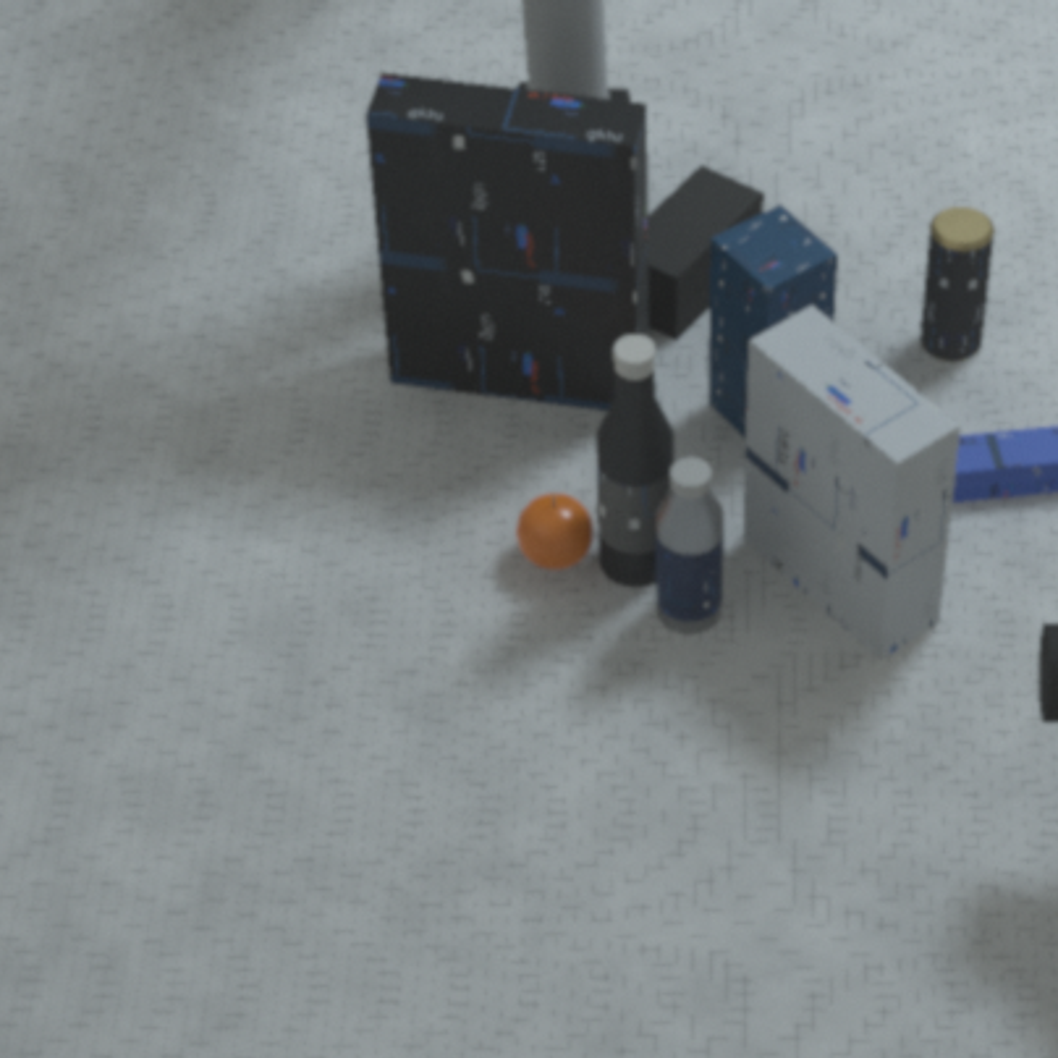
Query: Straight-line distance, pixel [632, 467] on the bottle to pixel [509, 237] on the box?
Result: 0.23 meters.
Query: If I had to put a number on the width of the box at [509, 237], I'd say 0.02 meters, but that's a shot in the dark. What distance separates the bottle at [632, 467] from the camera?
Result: 2.29 meters.
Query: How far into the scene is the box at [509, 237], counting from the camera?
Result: 2.39 meters.
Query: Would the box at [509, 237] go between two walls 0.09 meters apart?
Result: No.
